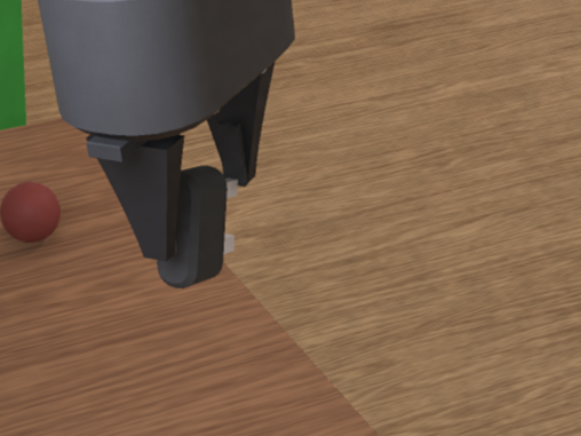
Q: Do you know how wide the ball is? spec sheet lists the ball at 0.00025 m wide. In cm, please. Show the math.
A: 0.00025 m can't be right, so I'll go by the picture.
Distance ≈ 110.7 cm
Edge pixels: (0, 212), (60, 212)
Size in pixels = 60 - 0 = 60 px
Focal length ≈ 1470 px
Physical size = distance · size in pixels / focal length = 110.7 · 60 / 1470 = 4.5 cm
